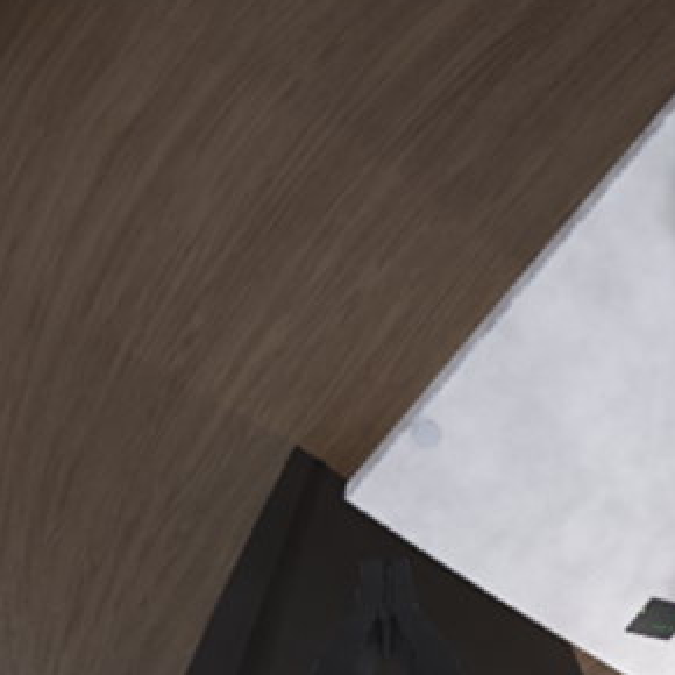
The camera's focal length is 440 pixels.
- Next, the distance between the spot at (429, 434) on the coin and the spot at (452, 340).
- Somewhere around 0.765 m.
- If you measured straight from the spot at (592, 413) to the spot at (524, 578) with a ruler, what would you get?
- roughly 0.164 m
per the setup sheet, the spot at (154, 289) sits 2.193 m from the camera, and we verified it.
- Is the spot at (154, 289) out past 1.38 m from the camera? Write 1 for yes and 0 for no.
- 1
